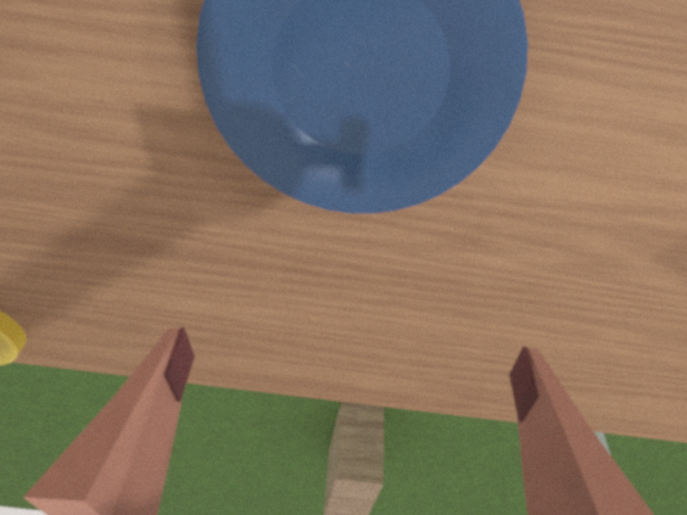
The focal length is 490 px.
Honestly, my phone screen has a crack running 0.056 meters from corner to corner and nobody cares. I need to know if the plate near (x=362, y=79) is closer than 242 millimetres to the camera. nope
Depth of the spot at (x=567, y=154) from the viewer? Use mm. 318 millimetres.
